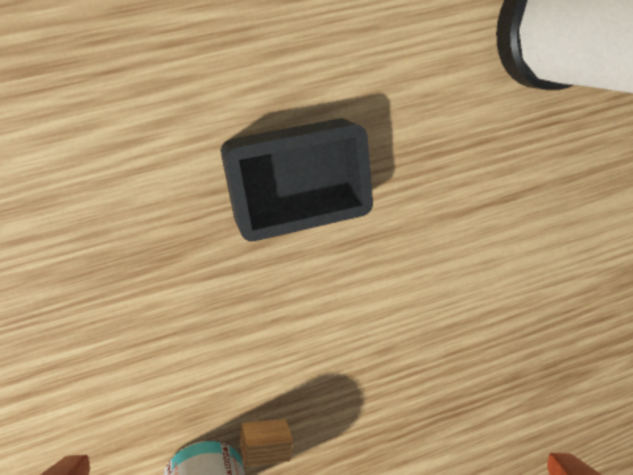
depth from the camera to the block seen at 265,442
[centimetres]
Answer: 41.4 centimeters.
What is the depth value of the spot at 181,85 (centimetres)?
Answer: 32.7 centimeters.
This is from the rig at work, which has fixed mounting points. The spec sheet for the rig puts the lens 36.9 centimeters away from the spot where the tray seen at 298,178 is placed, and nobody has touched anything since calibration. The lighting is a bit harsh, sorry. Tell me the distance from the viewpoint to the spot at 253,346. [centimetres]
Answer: 41.1 centimeters.
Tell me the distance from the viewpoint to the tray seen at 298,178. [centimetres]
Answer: 36.9 centimeters.
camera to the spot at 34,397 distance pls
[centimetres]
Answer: 37.3 centimeters.
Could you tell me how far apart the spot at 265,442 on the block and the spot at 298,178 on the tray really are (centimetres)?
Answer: 21.4 centimeters.
